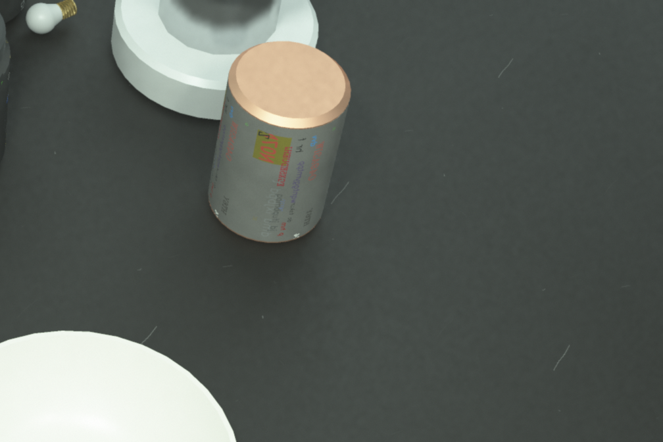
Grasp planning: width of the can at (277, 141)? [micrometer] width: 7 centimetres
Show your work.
True size: about 7.0 cm (your figure)
There's nothing to calculate: the width is 7.0 cm.
